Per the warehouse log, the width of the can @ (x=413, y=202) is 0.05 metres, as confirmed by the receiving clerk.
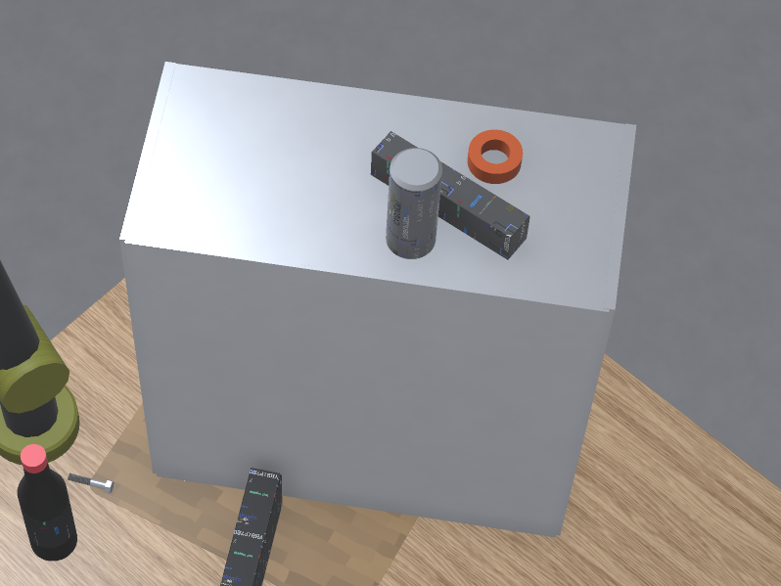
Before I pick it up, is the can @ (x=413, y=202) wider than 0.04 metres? yes
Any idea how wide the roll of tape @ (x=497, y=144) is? 0.05 metres wide.
